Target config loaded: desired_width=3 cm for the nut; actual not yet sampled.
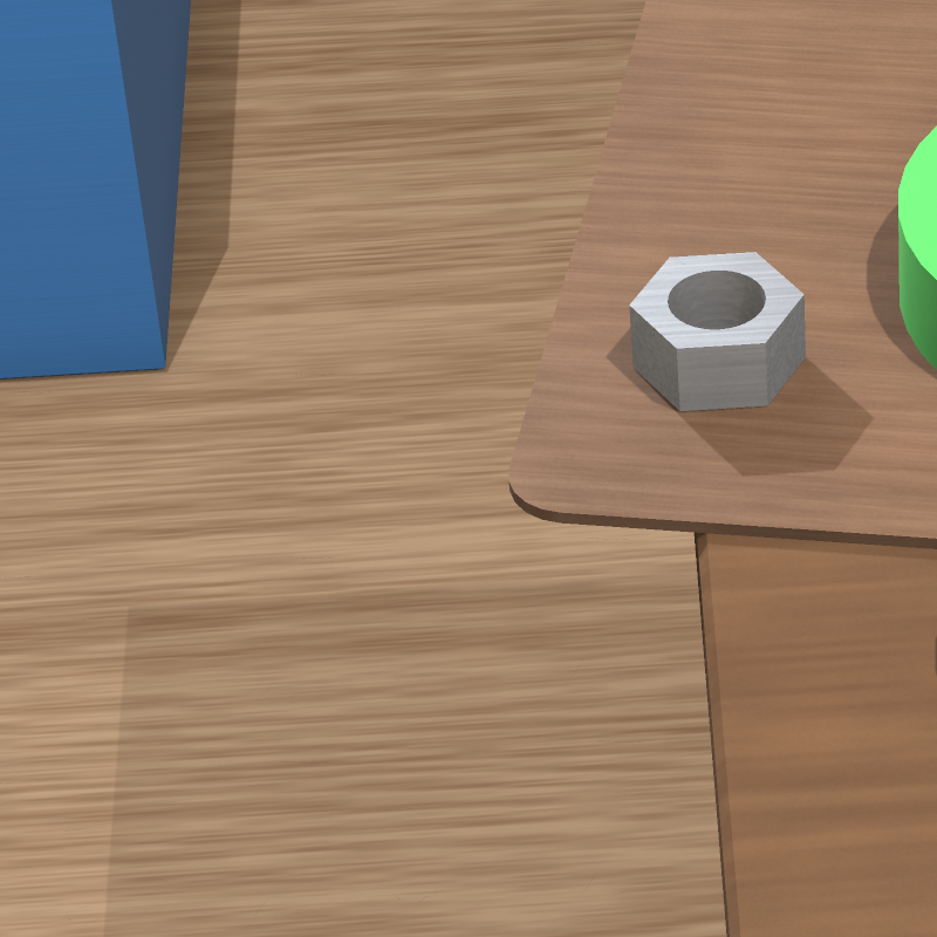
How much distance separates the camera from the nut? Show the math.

True size ≈ 3.6 cm
Opposite edges: (632, 337), (804, 326)
Apparent size = √((804 − 632)² + (337 − 326)²) = 172 px
Focal length ≈ 4320 px
Distance = focal length × true size / apparent size = 4320 × 3.6 / 172 = 90.4 cm
